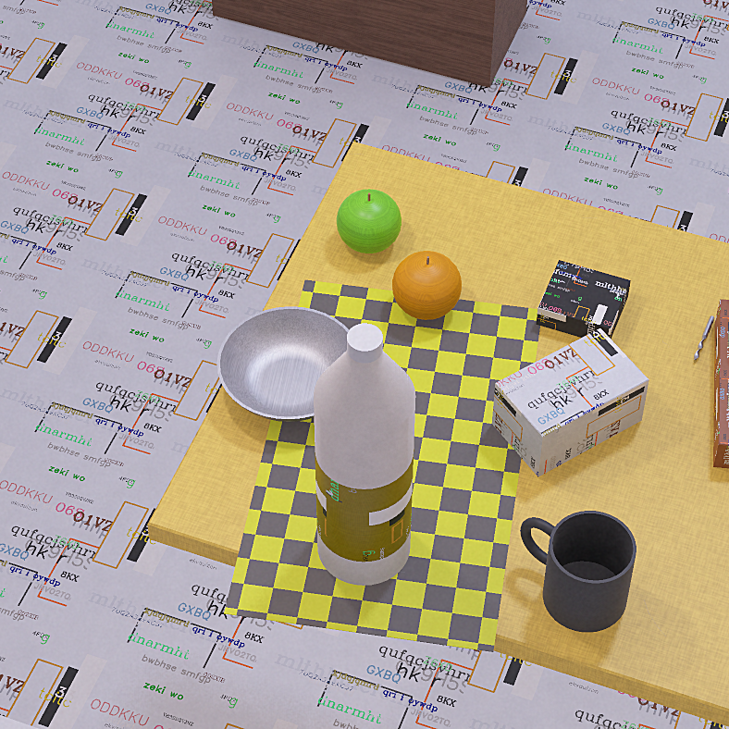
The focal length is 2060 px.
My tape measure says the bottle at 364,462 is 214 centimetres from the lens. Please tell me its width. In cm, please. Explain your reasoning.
Depth ≈ 214.0 cm (your figure)
Opposite edges: (315, 454), (413, 454)
Apparent size = 413 - 315 = 98 px
Physical size = depth * apparent size / focal length = 214.0 * 98 / 2060 = 10.2 cm
